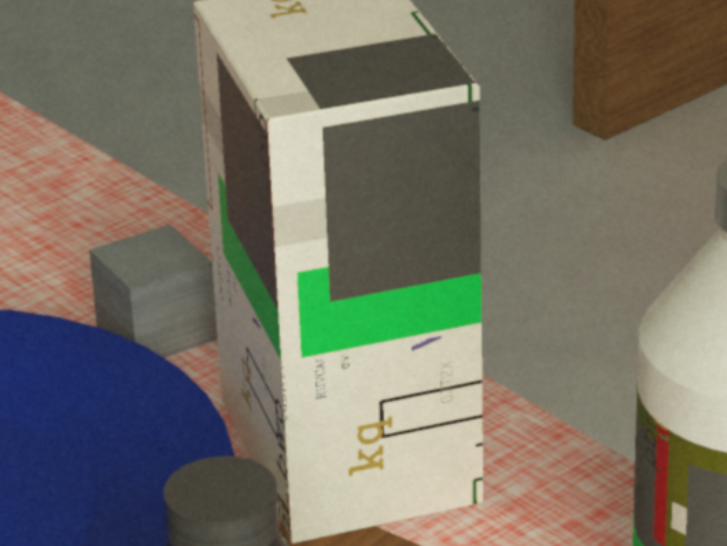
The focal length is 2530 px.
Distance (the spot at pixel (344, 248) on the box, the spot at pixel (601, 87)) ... 215.4 centimeters
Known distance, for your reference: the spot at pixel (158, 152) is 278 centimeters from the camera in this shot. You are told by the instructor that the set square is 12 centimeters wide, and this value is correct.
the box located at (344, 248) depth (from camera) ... 74 centimeters
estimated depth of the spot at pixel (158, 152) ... 278 centimeters
